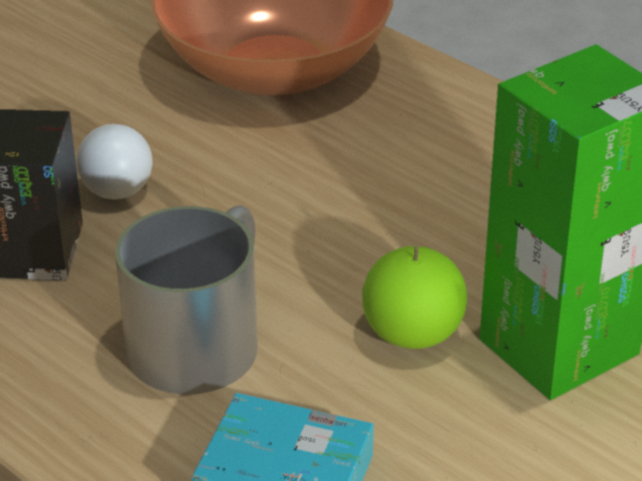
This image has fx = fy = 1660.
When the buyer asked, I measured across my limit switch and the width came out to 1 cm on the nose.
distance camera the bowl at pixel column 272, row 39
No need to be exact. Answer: 133 cm
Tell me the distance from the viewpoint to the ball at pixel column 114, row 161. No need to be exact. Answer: 114 cm
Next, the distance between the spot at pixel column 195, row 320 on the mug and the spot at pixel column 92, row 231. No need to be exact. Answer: 19 cm
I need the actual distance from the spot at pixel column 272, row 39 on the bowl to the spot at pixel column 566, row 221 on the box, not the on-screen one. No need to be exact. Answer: 47 cm
